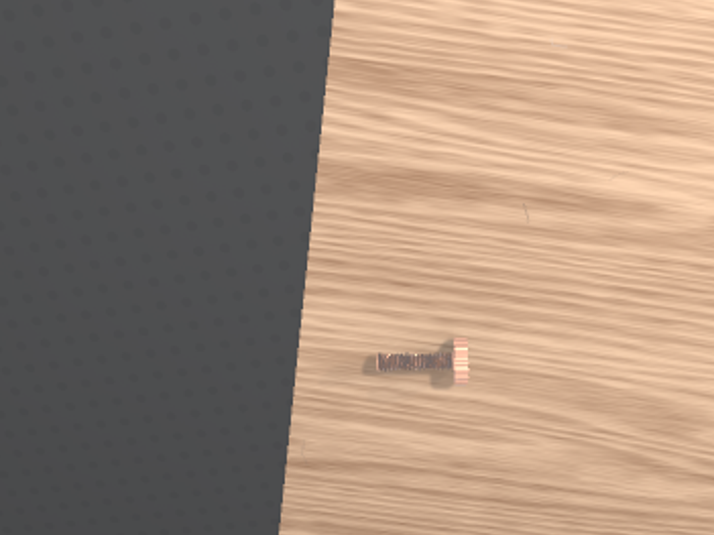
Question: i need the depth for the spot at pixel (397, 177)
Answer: Looks like 23.4 centimeters.

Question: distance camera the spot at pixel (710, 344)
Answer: Its depth is about 24.9 centimeters.

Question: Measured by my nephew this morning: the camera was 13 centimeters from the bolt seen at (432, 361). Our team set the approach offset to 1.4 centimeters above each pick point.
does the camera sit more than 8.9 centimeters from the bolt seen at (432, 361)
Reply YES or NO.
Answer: YES

